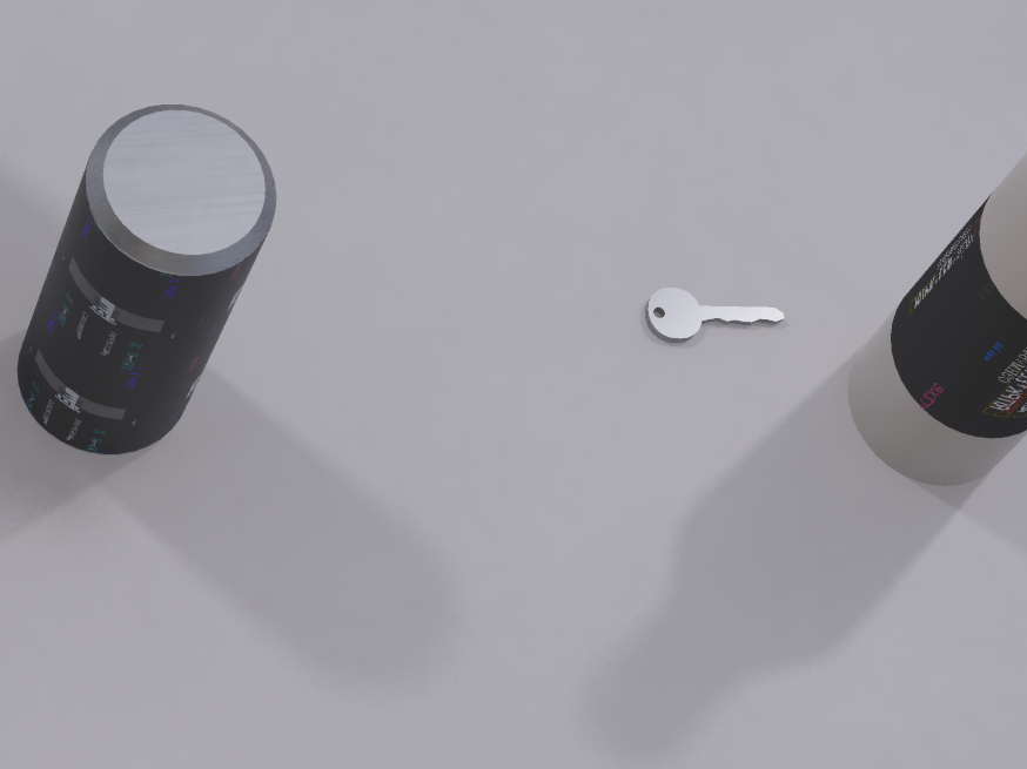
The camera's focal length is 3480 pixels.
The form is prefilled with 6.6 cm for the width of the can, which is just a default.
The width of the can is 5.2 cm.
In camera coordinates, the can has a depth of 95.5 cm.
